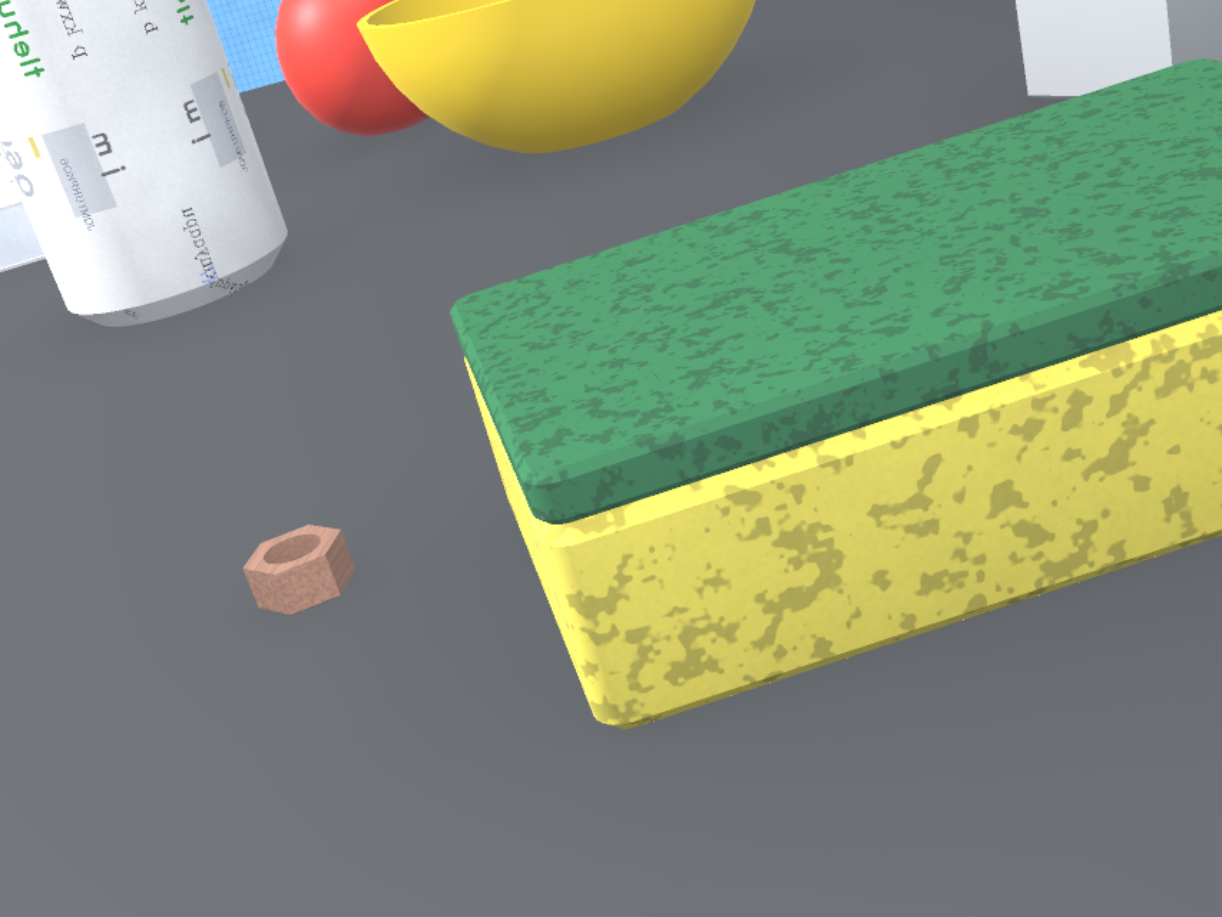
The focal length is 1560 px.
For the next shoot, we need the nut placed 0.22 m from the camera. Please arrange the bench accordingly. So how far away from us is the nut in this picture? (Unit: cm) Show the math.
Real span ≈ 1.5 cm
Endpoints: (251, 589), (348, 550)
Span in the image = √((348 − 251)² + (589 − 550)²) = 105 px
Depth = focal length × real span ÷ span in the image = 1560 × 1.5 ÷ 105 = 22.3 cm
